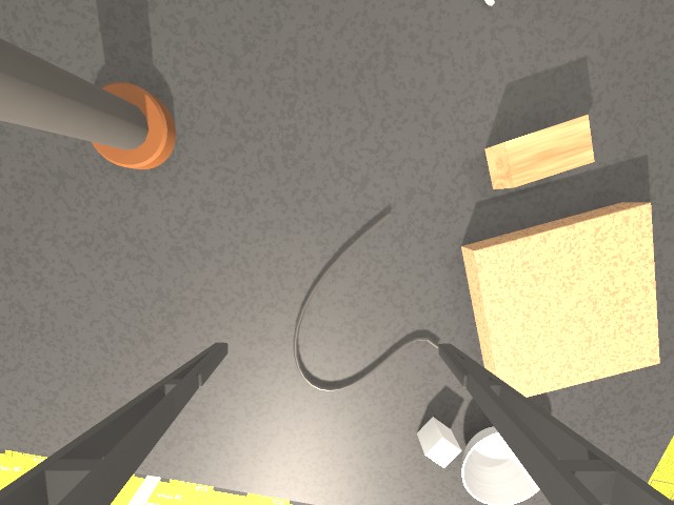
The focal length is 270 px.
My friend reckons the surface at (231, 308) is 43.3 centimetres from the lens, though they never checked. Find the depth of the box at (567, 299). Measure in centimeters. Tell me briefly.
The camera is 33.2 centimetres from the box at (567, 299).
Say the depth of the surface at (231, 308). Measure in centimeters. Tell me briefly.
Roughly 36 centimetres from the viewpoint.
